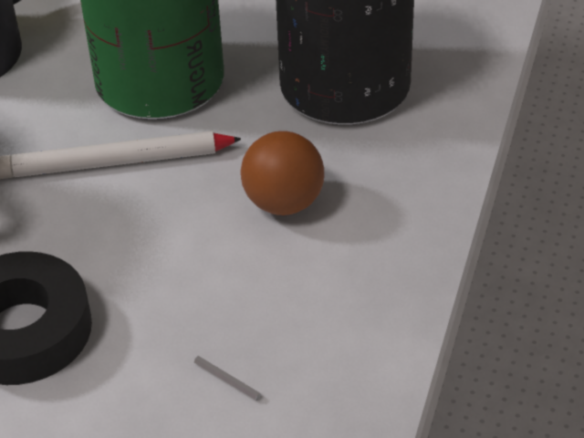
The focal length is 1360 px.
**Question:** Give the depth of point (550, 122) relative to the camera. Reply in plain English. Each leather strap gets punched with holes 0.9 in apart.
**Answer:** 67 in, roughly.

